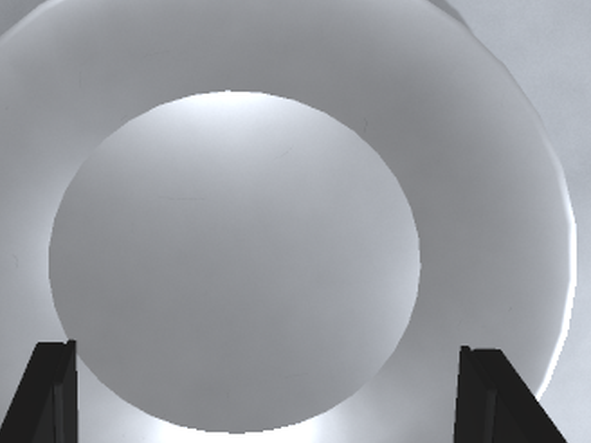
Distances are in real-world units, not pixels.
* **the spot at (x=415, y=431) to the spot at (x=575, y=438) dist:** 7 cm.
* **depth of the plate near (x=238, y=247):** 33 cm.
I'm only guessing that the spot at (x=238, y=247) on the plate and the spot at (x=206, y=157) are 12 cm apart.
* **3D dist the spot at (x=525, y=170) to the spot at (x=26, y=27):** 18 cm.
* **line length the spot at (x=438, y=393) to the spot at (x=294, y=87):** 13 cm.
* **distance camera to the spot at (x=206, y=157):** 31 cm.
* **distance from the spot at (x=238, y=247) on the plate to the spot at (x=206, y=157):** 4 cm.
